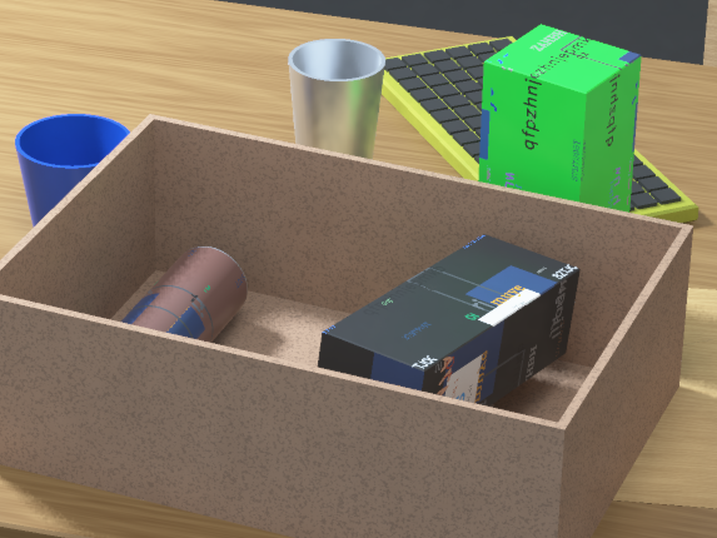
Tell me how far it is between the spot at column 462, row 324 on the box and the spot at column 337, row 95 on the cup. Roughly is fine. about 0.3 m
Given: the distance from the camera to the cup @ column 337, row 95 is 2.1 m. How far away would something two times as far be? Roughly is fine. 4.2 m
